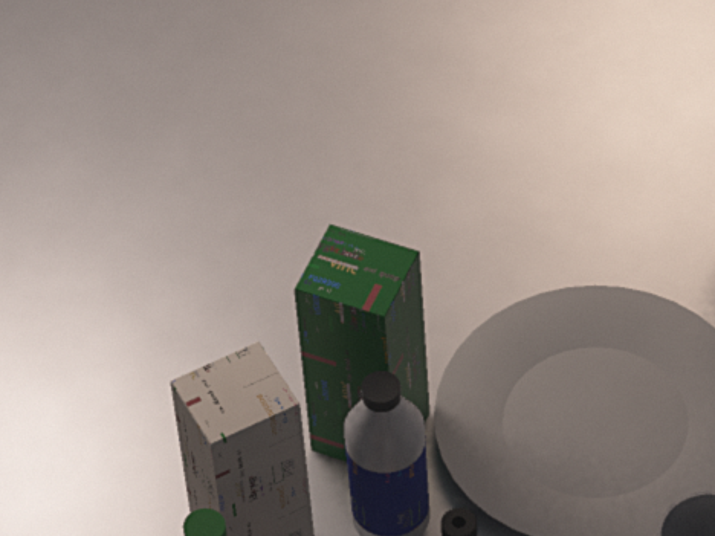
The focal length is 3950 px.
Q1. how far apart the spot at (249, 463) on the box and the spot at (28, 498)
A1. 0.9 feet

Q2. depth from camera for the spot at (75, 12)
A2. 11.4 feet

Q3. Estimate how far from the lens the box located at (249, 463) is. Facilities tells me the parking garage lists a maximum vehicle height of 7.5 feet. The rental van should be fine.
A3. 9.7 feet

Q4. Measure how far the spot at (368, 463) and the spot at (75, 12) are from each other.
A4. 2.1 feet

